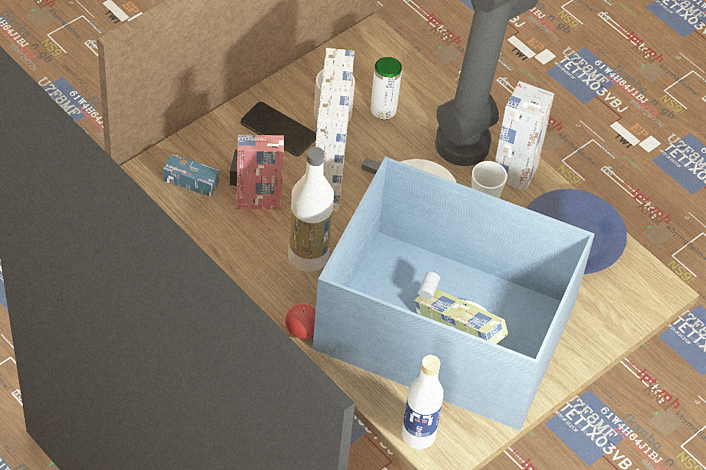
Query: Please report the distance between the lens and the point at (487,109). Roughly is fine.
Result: The depth is 3.6 metres.
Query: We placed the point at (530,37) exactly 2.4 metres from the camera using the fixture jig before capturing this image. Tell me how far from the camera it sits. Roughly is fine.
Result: The stated value is 2.4 metres.
